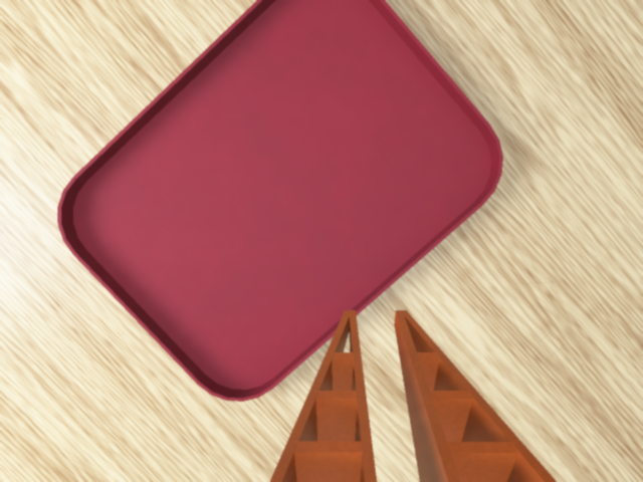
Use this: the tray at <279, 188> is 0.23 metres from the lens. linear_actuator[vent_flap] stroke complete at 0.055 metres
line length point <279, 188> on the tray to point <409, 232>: 0.081 metres.
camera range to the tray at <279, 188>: 0.23 metres.
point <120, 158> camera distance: 0.229 metres.
